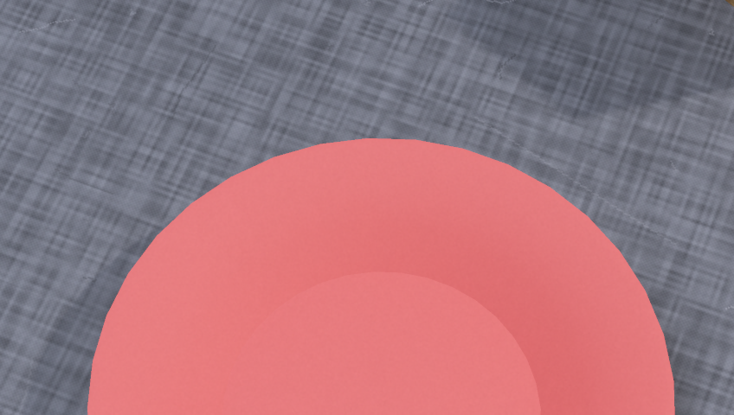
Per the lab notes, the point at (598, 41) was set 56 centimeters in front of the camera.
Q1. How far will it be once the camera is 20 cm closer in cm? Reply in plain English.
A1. That comes to 36 cm.

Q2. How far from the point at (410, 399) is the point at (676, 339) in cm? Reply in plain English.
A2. Taking depth into account, the point at (676, 339) and the point at (410, 399) are 7 cm apart.

